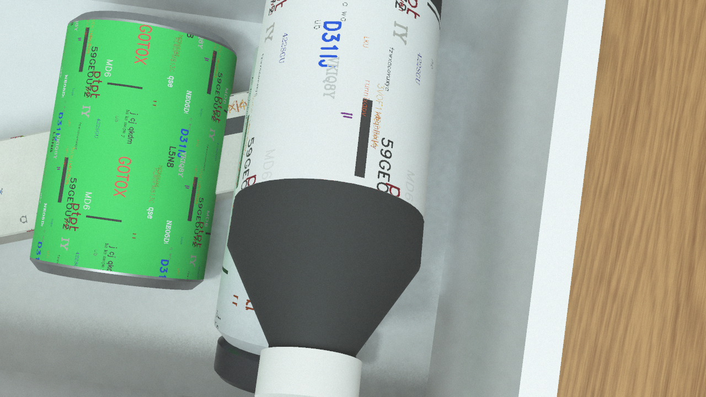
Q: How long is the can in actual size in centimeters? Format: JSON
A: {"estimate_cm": 10.9}
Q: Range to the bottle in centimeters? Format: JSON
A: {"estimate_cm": 24.9}
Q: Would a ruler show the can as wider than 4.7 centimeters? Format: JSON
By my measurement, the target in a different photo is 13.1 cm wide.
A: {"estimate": true}
